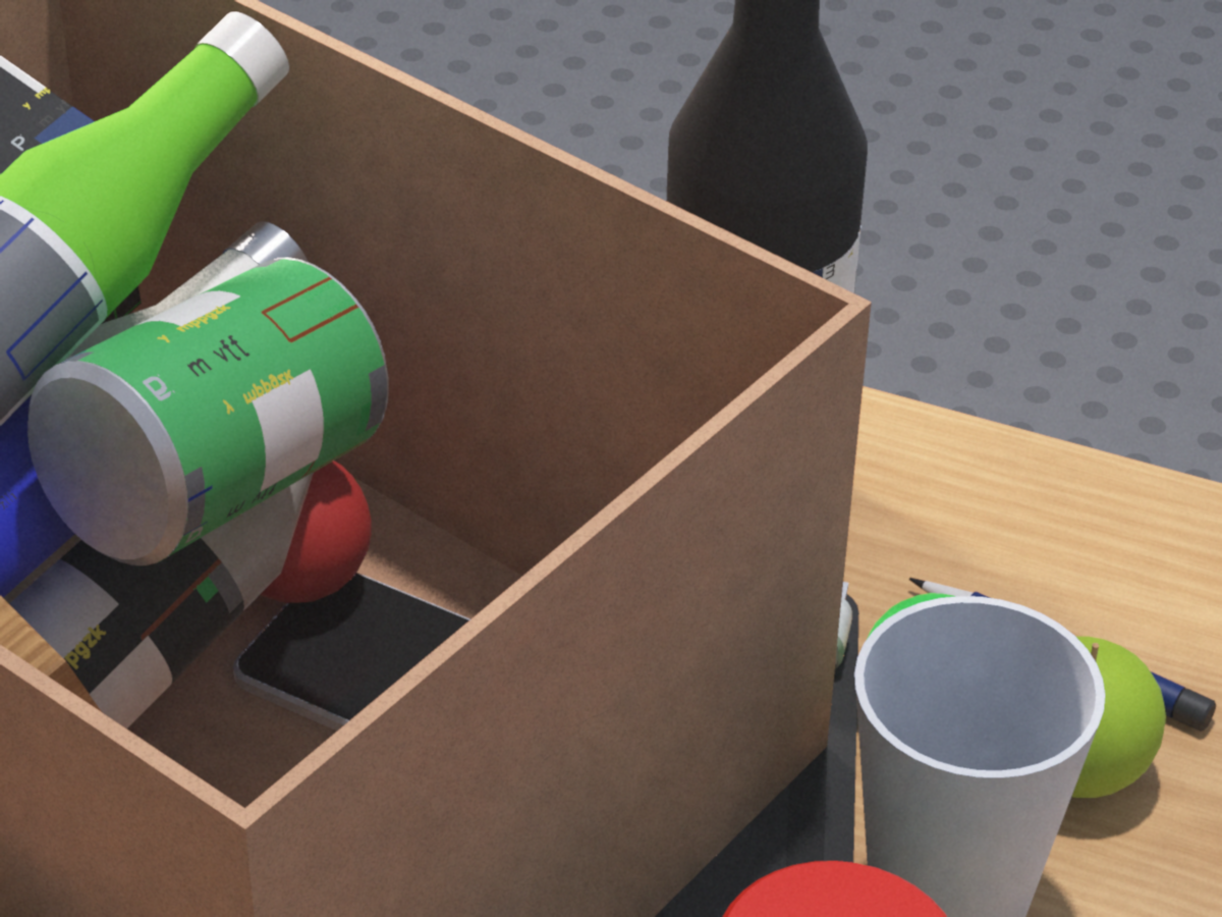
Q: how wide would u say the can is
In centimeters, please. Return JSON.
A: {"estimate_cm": 7.2}
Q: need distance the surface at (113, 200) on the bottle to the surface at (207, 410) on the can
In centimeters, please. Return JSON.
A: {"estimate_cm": 8.6}
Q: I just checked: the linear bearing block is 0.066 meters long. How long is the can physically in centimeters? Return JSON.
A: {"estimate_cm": 12.6}
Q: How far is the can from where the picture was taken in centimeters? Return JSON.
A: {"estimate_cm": 94.8}
